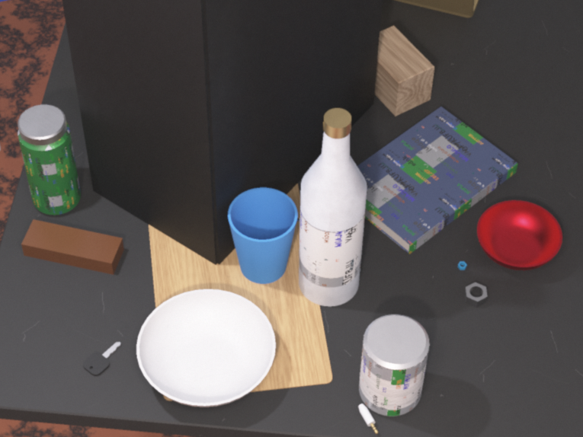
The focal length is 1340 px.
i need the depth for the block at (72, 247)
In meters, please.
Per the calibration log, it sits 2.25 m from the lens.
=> 2.25 m
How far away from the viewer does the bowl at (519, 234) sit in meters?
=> 2.31 m
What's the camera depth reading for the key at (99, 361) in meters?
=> 2.14 m
